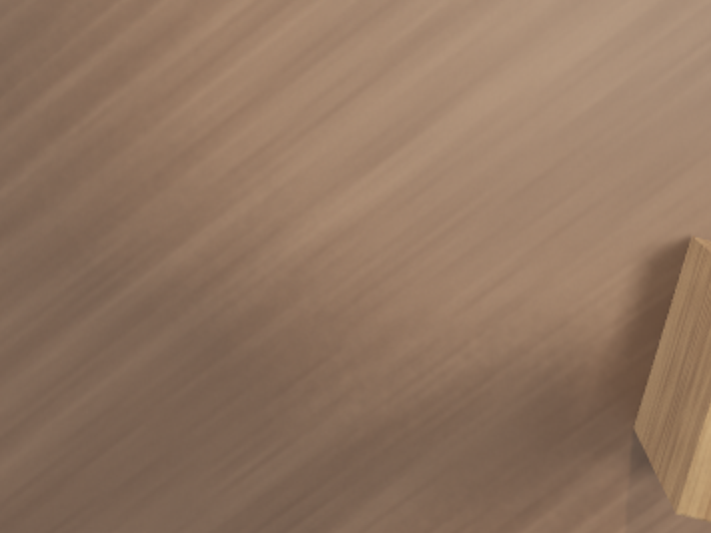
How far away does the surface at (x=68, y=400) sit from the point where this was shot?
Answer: 234 mm
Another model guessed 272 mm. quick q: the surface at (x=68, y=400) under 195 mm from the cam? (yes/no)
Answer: no
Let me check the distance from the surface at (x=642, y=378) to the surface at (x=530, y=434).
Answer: 25 mm
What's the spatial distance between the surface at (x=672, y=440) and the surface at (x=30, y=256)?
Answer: 126 mm
